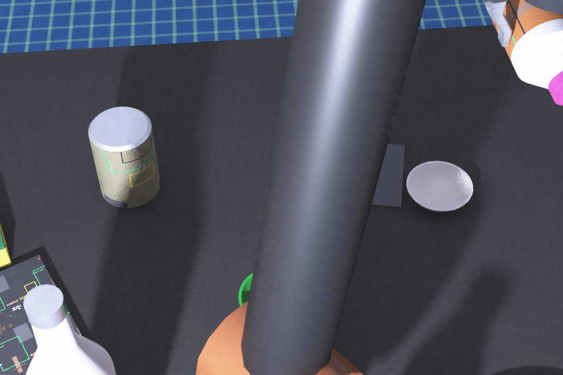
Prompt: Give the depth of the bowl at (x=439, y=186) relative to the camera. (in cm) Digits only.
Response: 119

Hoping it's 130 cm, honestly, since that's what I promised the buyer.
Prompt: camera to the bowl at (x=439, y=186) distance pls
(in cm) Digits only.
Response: 119

